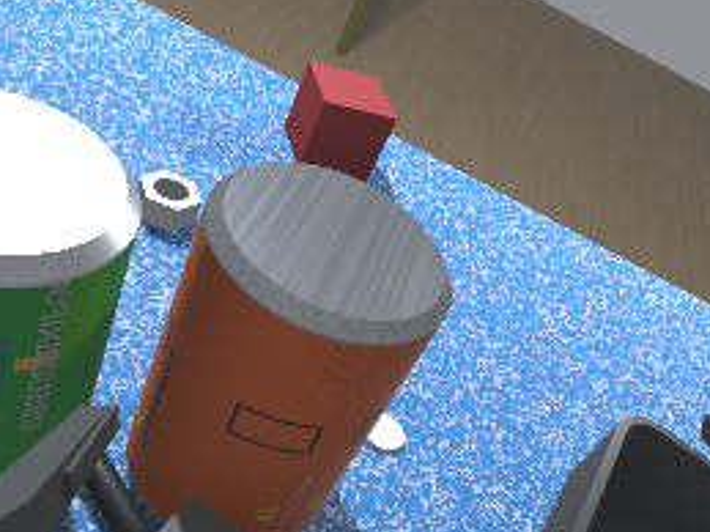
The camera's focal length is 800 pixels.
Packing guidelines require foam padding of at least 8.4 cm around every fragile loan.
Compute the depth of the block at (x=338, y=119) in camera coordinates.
Maybe 44.3 cm.
